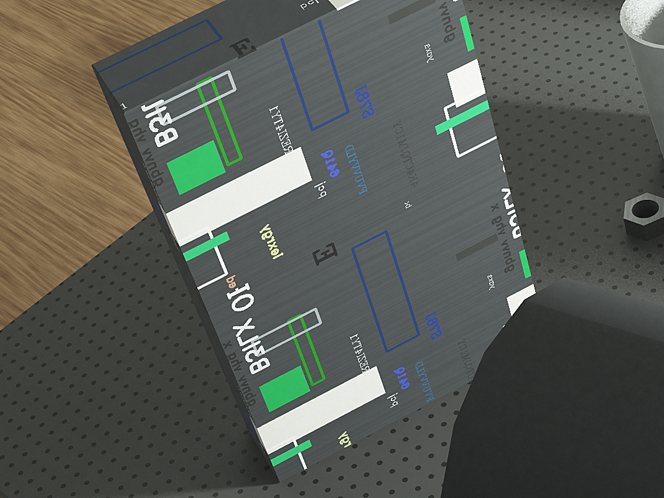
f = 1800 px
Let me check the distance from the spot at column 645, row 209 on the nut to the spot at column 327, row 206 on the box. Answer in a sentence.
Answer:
My estimate is 10.5 inches.
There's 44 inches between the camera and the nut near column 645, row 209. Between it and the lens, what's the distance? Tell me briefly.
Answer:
From what you told me, 44 inches.
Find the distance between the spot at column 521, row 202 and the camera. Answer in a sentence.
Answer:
That's 45.7 inches.
